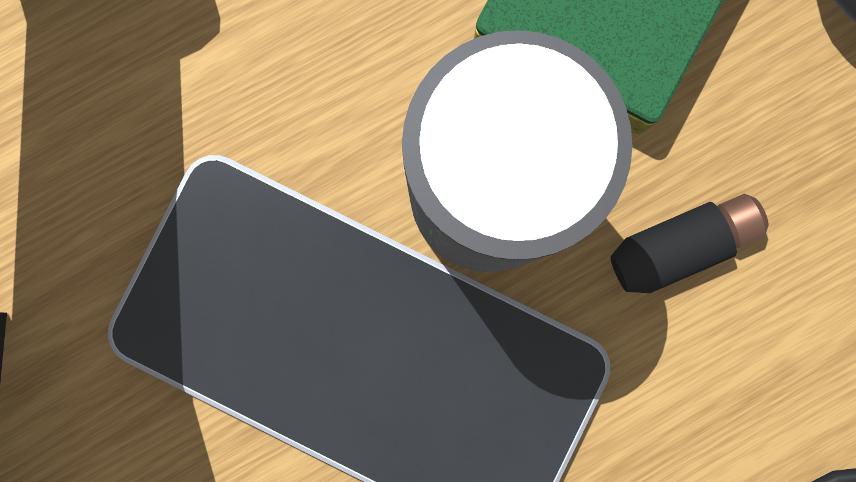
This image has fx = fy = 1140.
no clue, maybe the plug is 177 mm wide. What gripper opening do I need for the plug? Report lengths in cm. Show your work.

Distance ≈ 37.5 cm
Opposite edges: (678, 215), (702, 270)
Size in pixels = sqrt((702 - 678)^2 + (270 - 215)^2) = 60 px
Actual size = distance * size in pixels / focal length = 37.5 * 60 / 1140 = 2.0 cm
